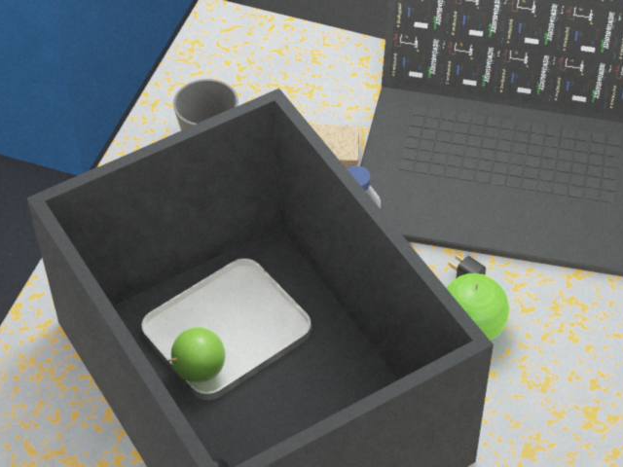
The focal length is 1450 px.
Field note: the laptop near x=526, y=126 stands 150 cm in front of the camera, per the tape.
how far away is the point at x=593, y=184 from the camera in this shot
145 cm.

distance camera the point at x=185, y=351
128 cm.

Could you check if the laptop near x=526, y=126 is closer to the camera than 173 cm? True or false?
True.

